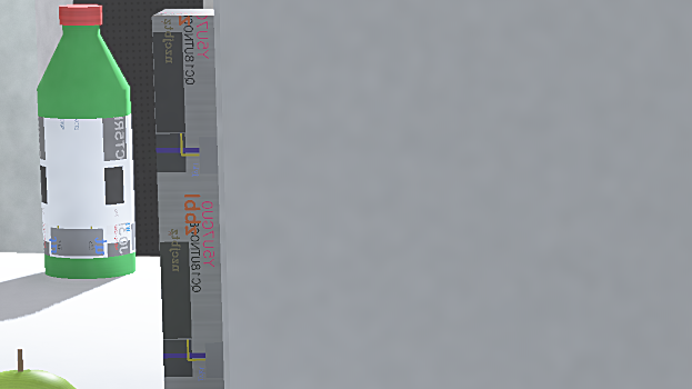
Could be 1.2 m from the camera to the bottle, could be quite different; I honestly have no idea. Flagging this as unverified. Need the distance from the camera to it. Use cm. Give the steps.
Real size ≈ 6.4 cm
Edge pixels: (39, 143), (131, 139)
Apparent size = √((131 - 39)² + (143 - 139)²) = 92 px
Focal length ≈ 2270 px
Distance = focal length · real size / apparent size = 2270 · 6.4 / 92 = 157.9 cm
